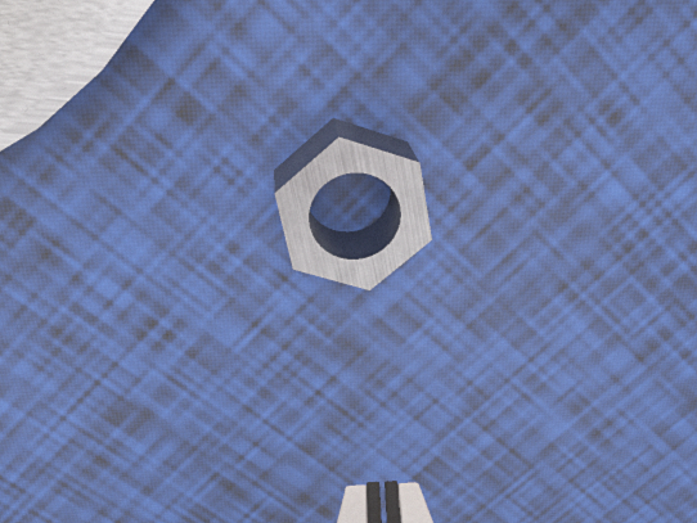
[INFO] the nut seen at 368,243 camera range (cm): 22.6
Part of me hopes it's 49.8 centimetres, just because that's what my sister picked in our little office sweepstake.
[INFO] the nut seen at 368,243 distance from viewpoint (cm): 22.6
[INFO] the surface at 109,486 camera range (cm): 26.6
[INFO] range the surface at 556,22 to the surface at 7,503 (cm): 22.7
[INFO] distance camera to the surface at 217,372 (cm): 25.2
